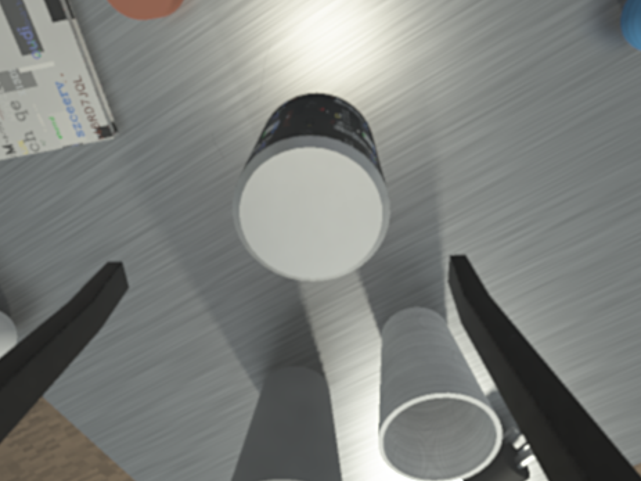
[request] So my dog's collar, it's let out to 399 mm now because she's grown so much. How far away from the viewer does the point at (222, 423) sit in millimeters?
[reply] Roughly 446 mm from the viewpoint.
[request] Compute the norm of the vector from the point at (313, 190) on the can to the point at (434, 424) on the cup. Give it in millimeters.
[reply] ~213 mm
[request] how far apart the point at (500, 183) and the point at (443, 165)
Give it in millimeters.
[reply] It comes to 42 mm.
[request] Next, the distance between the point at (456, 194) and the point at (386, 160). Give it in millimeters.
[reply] Around 55 mm, point to point.
